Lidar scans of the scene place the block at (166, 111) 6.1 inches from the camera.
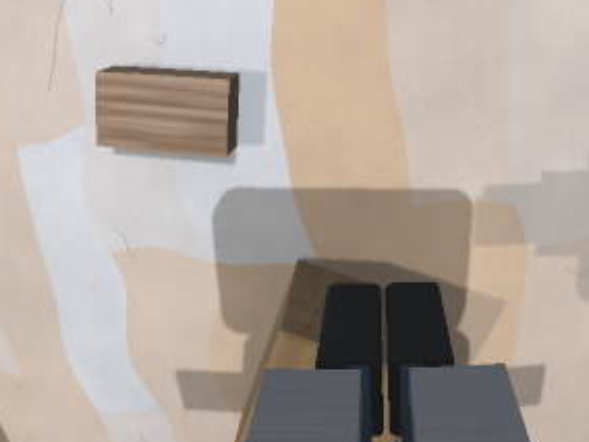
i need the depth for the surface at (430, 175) 6.5 inches.
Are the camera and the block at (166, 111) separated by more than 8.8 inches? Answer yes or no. No.
